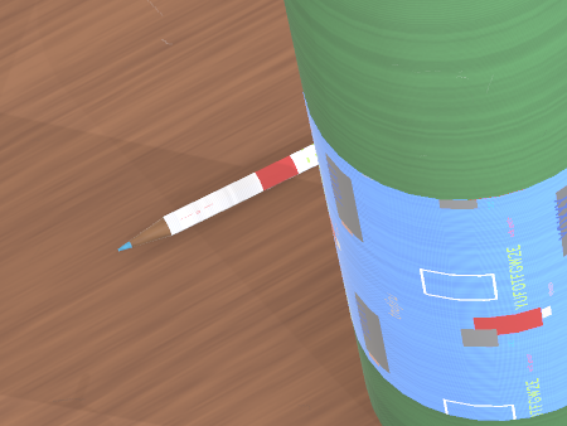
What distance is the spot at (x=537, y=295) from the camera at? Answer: 103.9 centimetres.
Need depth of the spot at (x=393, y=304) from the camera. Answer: Looks like 105.6 centimetres.
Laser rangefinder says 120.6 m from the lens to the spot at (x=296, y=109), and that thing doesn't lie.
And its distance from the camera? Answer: Roughly 120.6 centimetres. The 120.6 m figure must have the wrong number or unit.
